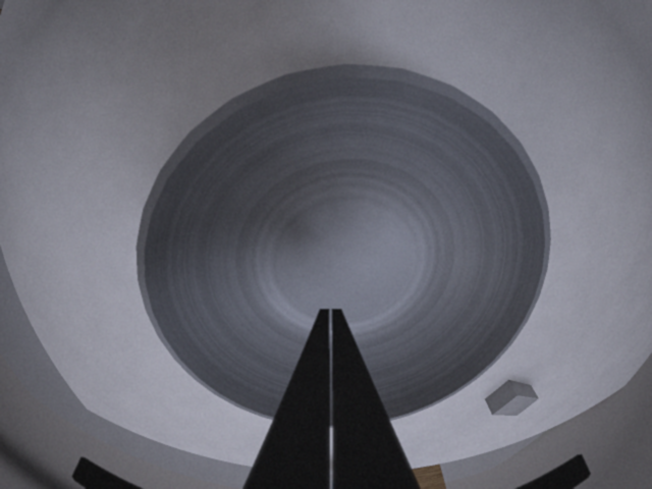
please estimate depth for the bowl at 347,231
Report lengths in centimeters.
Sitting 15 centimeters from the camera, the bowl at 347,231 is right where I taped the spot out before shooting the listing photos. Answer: 15 centimeters
